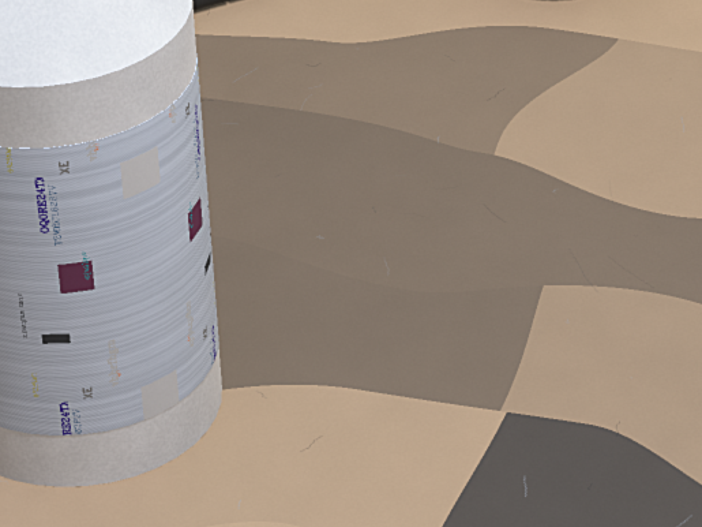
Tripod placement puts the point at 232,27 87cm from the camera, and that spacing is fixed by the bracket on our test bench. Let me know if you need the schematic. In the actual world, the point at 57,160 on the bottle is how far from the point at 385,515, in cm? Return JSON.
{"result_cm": 10.6}
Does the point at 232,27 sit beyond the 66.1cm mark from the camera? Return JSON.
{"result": true}
